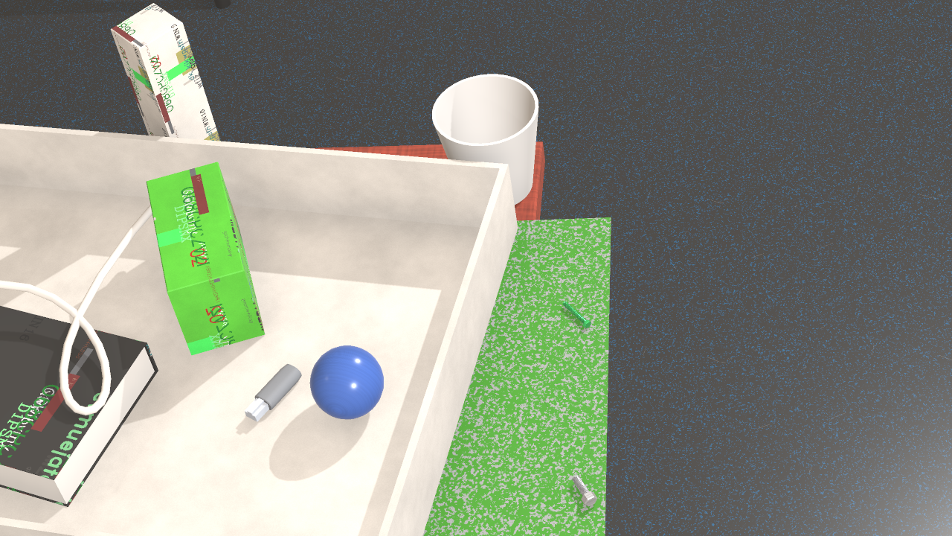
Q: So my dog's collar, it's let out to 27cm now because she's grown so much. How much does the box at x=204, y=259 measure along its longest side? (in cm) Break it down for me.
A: Depth ≈ 134.7 cm
Edges: (181, 171), (224, 345)
Size in pixels = sqrt((224 - 181)^2 + (345 - 171)^2) = 179 px
Focal length ≈ 1630 px
Real size = depth * size in pixels / focal length = 134.7 * 179 / 1630 = 14.8 cm
